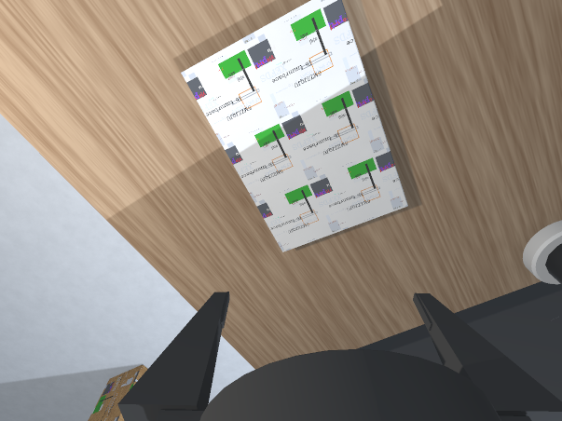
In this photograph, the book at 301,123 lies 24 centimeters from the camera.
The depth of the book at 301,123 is 24 centimeters.
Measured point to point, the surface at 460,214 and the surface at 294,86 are 18.6 centimeters apart.
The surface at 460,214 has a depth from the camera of 28.6 centimeters.
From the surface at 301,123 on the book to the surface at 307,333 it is 24 centimeters.
